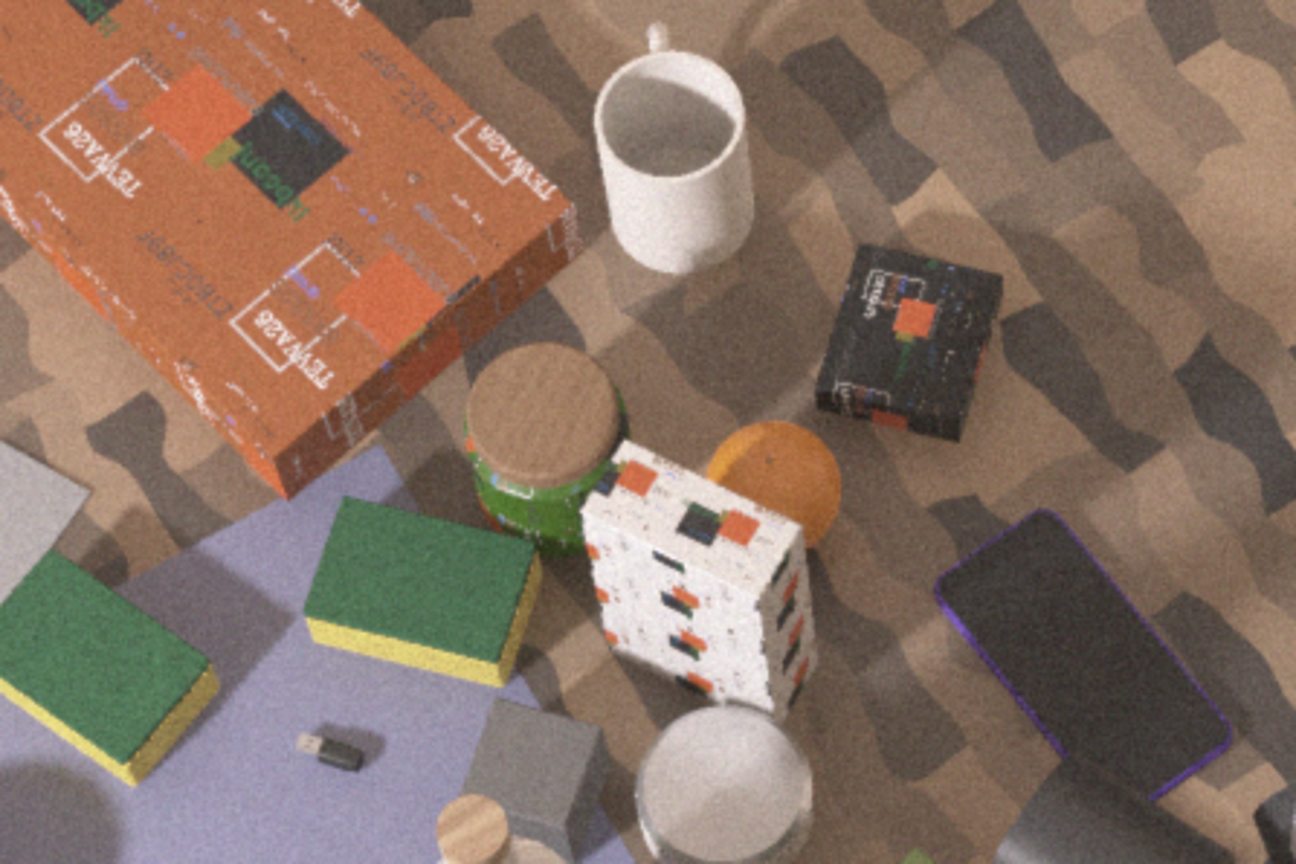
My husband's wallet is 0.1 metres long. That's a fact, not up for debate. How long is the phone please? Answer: Roughly 0.15 metres.
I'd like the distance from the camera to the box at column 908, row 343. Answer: Roughly 2.38 metres.
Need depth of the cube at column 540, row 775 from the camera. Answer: Roughly 2.26 metres.
